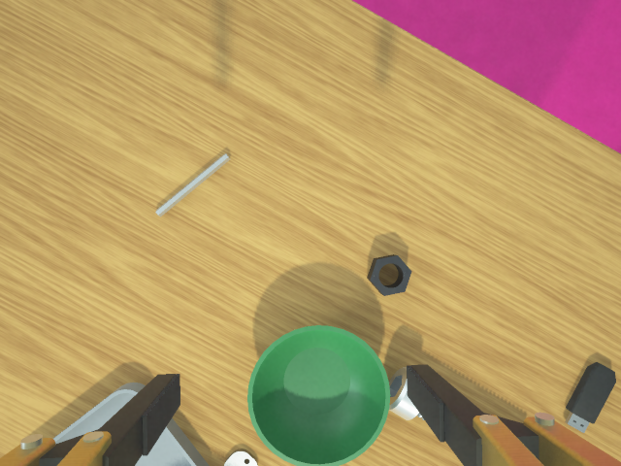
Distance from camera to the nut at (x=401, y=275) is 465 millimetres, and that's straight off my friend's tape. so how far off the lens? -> According to the information above, 465 millimetres.
